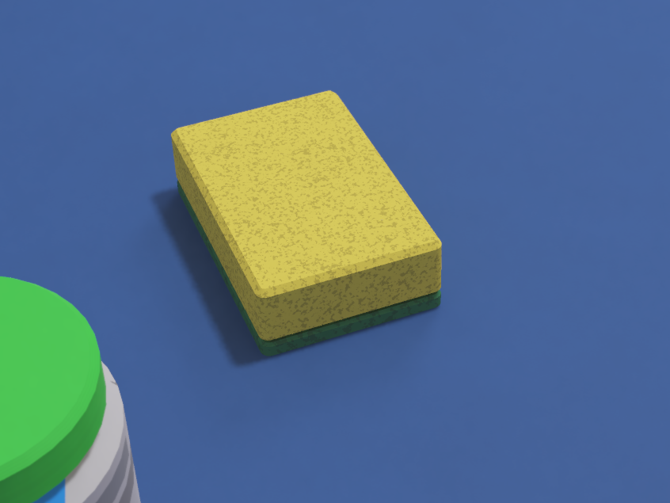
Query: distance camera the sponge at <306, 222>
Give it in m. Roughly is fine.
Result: 0.5
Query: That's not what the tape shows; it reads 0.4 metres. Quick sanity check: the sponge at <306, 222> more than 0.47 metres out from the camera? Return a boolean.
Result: false
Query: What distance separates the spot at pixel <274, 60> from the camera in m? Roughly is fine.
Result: 0.5
